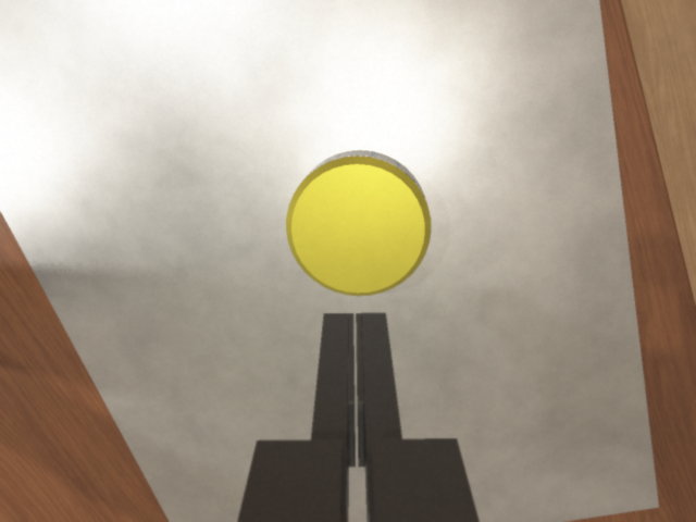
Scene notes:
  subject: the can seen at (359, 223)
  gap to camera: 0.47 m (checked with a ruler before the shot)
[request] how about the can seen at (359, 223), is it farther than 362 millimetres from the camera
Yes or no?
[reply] yes
